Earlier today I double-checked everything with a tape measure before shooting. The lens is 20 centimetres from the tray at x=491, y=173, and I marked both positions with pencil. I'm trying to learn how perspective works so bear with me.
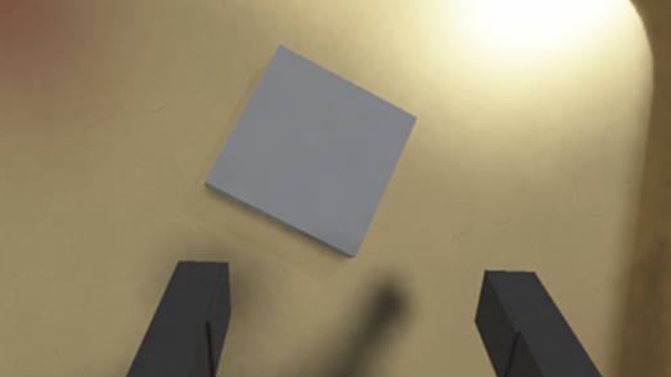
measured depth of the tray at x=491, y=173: 20 centimetres
